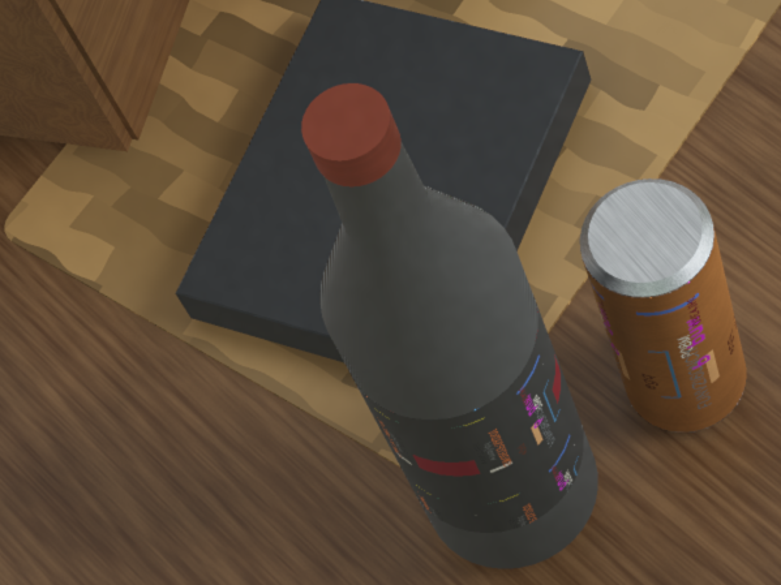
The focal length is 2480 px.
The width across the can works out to 5.2cm.
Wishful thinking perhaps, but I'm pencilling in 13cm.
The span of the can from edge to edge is 5.2cm.
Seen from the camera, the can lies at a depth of 96.5cm.
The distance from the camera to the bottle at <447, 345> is 88.8cm.
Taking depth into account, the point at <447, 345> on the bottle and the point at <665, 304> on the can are 11.5cm apart.
